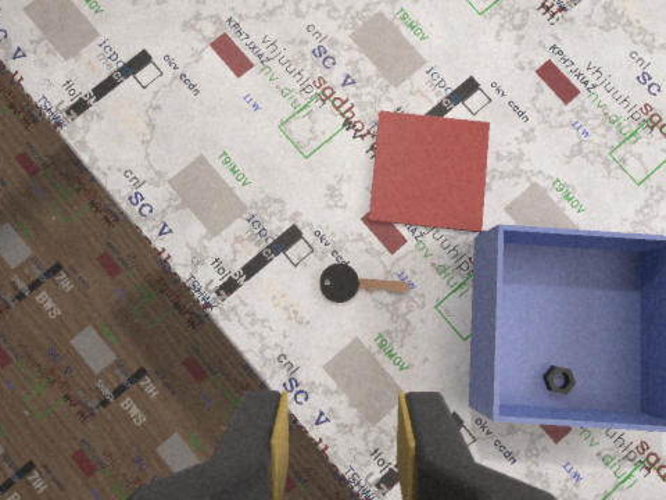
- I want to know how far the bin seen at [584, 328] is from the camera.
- Around 14.4 inches.
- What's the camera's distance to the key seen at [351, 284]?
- Close to 14.4 inches.
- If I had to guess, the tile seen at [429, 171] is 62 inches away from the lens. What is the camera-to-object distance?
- Depth: 14.8 inches.
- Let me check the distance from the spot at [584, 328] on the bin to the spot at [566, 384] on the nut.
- roughly 1.5 inches
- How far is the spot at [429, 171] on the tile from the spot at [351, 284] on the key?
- Straight line: 3.6 inches.
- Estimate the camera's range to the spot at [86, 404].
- About 37.8 inches from the camera.
